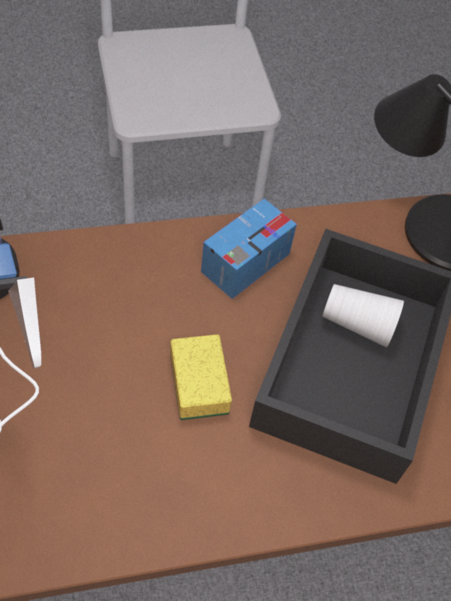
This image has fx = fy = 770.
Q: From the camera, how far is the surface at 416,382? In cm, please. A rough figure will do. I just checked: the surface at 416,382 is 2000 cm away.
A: About 103 cm, going by the photo. Is 2000 cm a typo?
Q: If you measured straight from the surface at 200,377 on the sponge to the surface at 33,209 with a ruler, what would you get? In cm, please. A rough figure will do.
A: approx. 153 cm
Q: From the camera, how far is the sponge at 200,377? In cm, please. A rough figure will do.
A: approx. 99 cm
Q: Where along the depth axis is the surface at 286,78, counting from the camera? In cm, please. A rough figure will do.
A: approx. 281 cm
